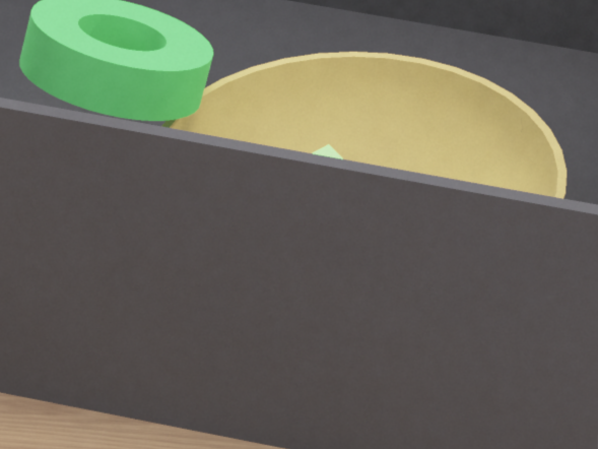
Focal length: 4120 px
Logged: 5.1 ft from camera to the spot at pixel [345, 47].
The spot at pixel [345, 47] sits 5.1 ft from the camera.
